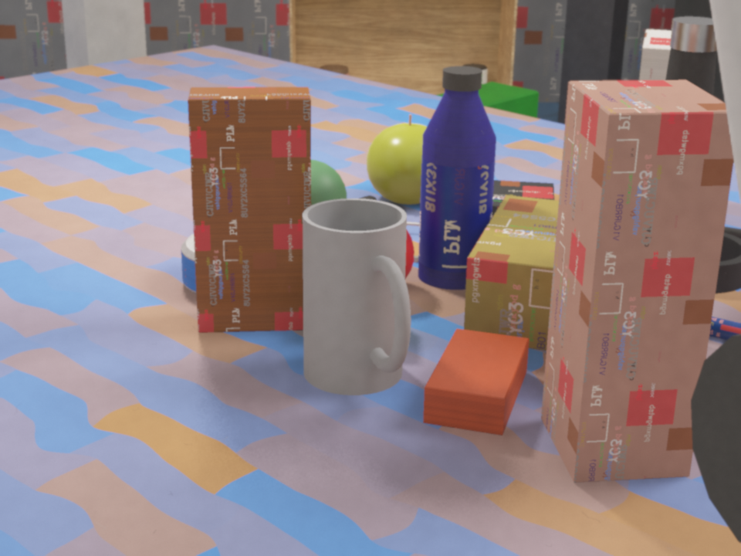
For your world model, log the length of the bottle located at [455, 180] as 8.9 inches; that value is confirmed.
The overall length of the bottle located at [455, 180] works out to 8.9 inches.
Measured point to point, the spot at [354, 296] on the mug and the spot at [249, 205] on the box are 6.3 inches apart.
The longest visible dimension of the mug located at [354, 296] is 6.7 inches.
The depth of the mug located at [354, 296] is 37.1 inches.
